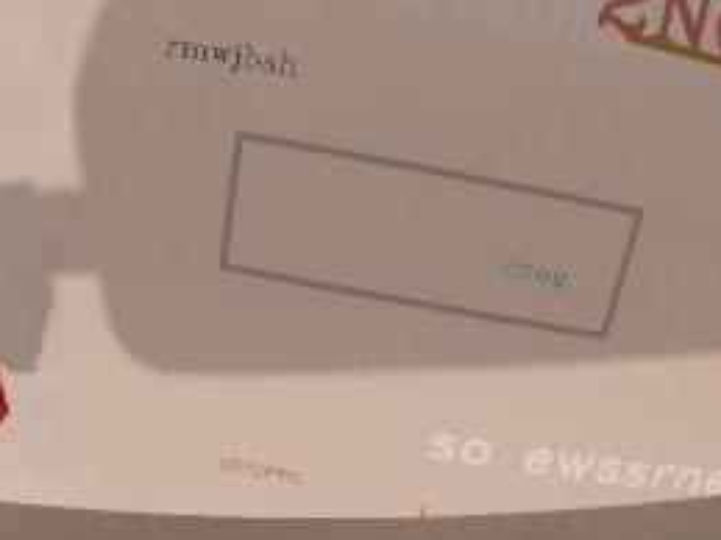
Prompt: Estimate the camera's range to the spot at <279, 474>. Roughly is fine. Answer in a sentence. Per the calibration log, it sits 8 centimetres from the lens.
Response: The spot at <279, 474> is at a depth of 8 centimetres.

